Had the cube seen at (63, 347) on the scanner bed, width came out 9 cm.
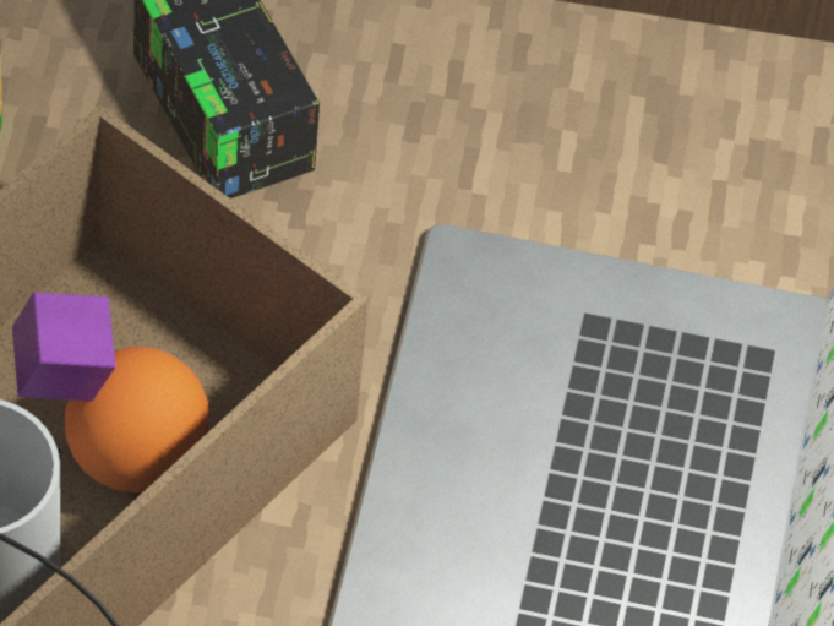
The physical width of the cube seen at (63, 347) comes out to 9 cm.
